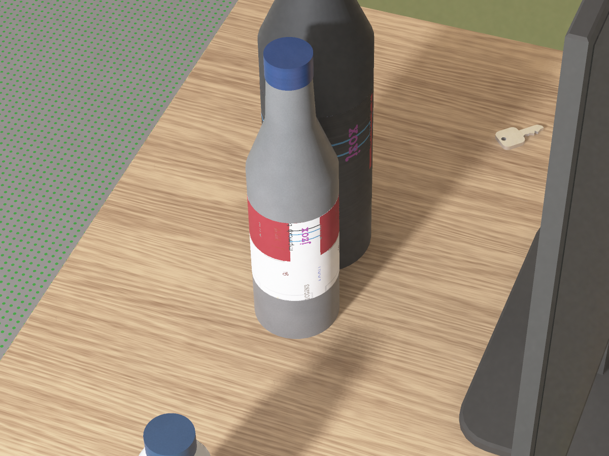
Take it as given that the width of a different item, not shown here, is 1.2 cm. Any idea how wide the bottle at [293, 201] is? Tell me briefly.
Around 5.9 cm across.
